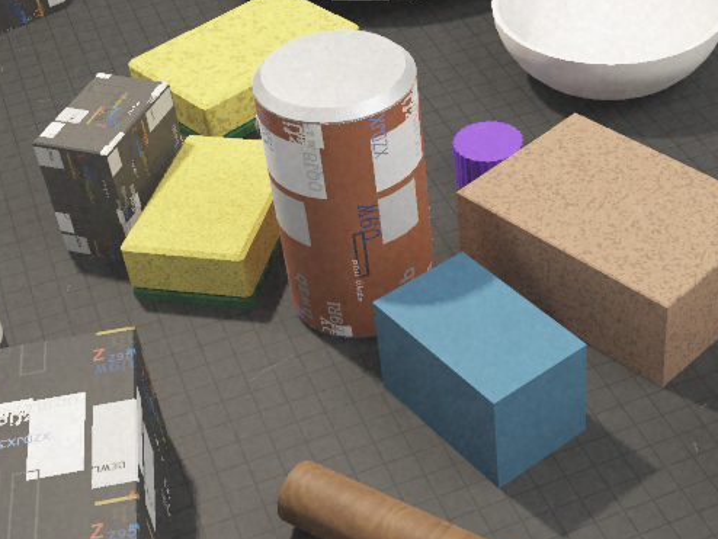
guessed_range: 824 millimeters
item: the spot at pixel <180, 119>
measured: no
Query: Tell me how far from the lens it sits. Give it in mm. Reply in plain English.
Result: Somewhere near 722 millimeters.
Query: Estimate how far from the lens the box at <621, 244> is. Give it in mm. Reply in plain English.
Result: It's about 551 millimeters away.
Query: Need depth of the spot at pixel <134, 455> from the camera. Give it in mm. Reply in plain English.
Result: It's roughly 469 millimeters from the lens.
